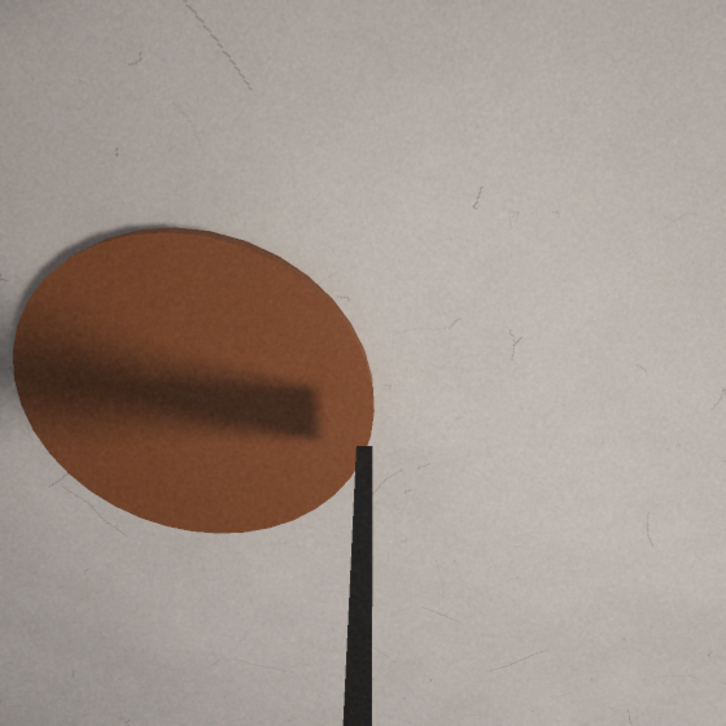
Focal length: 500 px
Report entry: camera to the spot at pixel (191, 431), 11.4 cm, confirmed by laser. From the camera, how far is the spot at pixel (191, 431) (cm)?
11.4 cm

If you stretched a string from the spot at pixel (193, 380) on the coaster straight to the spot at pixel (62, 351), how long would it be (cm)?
~2.7 cm

